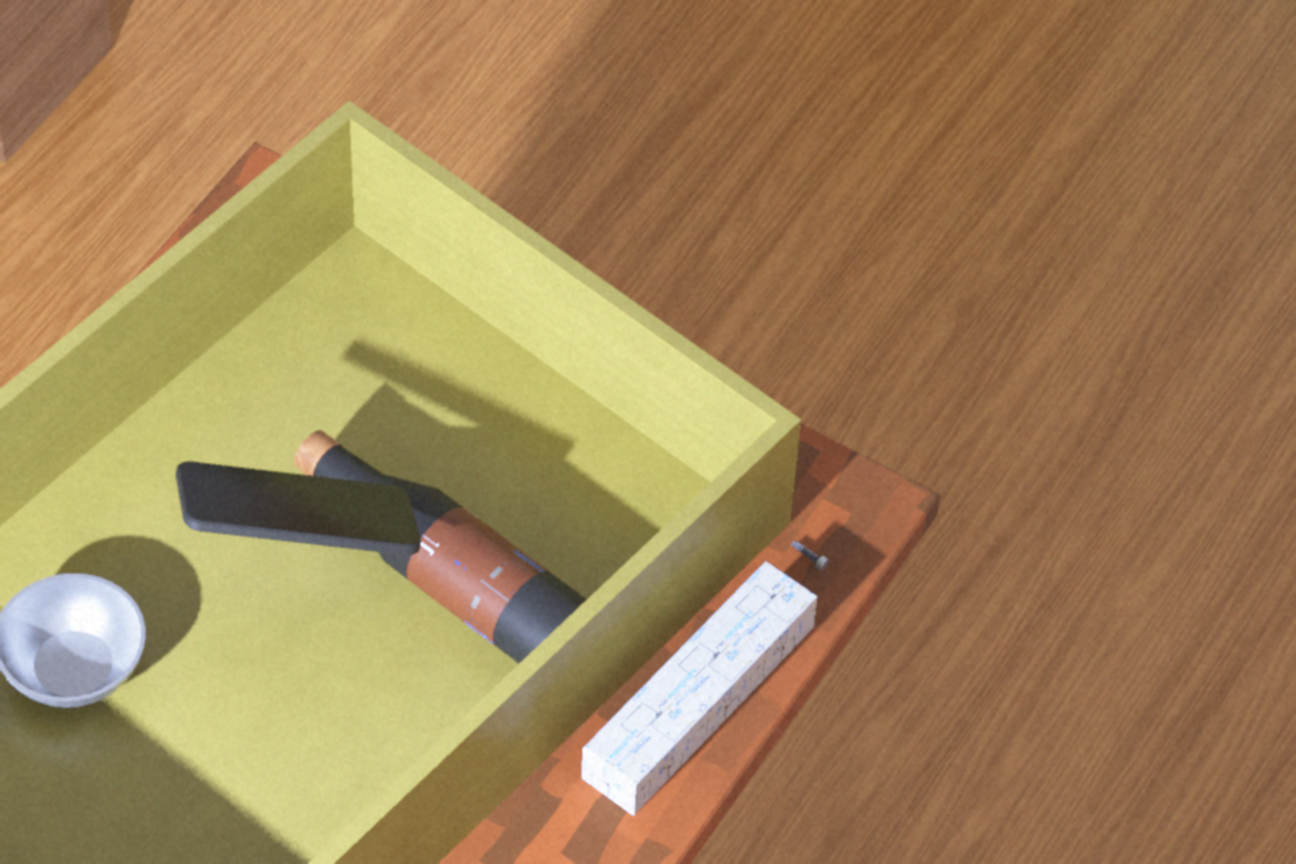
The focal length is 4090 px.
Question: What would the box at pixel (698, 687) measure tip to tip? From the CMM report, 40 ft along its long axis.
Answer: Roughly 0.6 ft. The 40 ft figure must have the wrong number or unit.

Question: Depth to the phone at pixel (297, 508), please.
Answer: 8.6 ft

